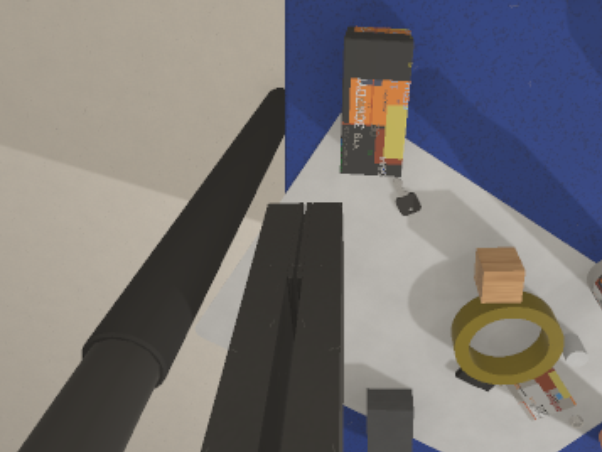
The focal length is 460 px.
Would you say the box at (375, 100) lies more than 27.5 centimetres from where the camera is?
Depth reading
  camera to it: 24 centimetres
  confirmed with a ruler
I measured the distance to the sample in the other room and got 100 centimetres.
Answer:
No
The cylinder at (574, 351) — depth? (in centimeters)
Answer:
The camera sees the cylinder at (574, 351) at a depth of 34.2 centimetres.
